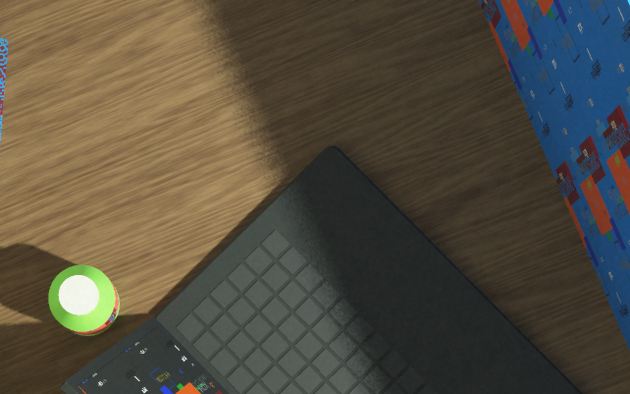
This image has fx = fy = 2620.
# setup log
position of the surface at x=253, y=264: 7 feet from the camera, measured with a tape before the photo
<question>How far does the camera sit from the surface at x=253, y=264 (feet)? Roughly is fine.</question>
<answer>7 feet</answer>
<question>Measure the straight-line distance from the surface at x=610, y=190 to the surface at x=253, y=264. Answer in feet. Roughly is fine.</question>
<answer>1 foot</answer>
